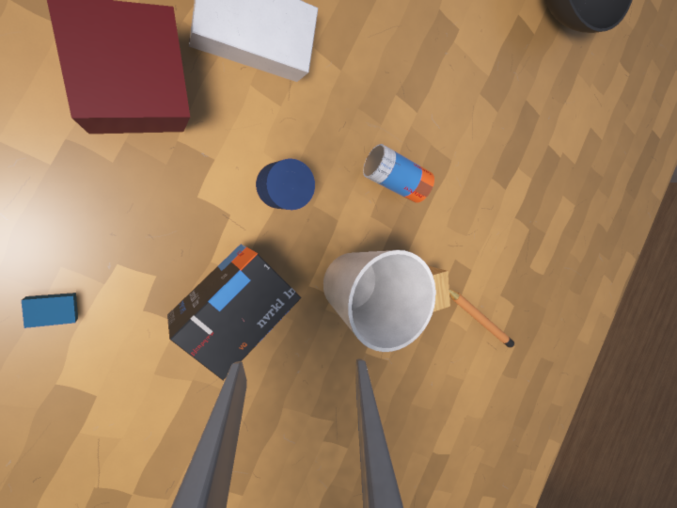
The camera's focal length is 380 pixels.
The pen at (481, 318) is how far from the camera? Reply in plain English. Relative to the camera, the pen at (481, 318) sits at a depth of 443 millimeters.
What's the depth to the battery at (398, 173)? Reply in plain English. Seen from the camera, the battery at (398, 173) lies at a depth of 341 millimeters.
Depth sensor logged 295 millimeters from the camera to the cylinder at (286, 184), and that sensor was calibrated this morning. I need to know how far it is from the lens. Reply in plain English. The cylinder at (286, 184) sits 295 millimeters from the camera.
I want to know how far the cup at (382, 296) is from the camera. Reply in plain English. The distance between the lens and the cup at (382, 296) is 369 millimeters.
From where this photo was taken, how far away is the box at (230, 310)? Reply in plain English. The box at (230, 310) is at a depth of 265 millimeters.
